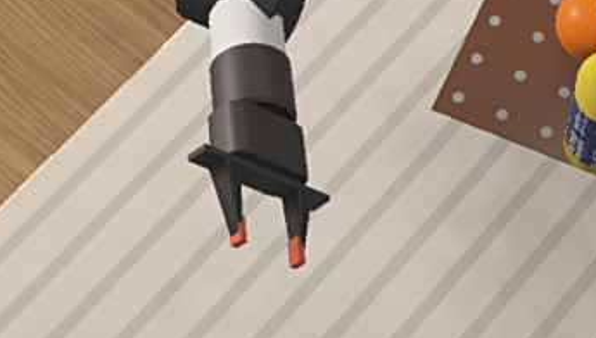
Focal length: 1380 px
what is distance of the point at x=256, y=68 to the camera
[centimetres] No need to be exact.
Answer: The point at x=256, y=68 sits about 100 cm away.
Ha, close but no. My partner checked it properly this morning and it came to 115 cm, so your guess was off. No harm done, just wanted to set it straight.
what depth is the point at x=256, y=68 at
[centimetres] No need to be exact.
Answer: The depth is 115 cm.
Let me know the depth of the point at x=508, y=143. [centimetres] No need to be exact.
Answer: It's 136 cm away.
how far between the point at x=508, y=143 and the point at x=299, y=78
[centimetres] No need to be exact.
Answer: I get 22 cm.
